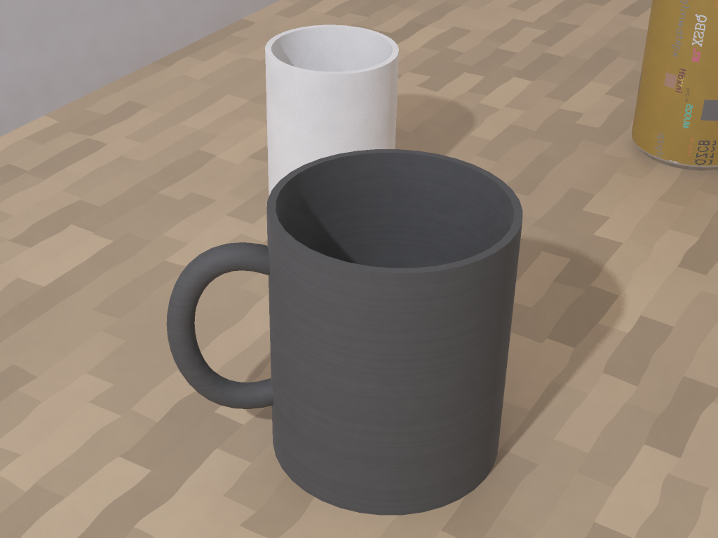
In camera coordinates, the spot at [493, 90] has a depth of 75 centimeters.
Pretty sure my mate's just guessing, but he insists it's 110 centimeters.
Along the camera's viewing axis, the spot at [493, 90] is 75 centimeters out.
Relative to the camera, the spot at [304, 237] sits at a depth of 44 centimeters.
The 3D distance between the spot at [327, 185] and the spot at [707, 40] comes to 28 centimeters.
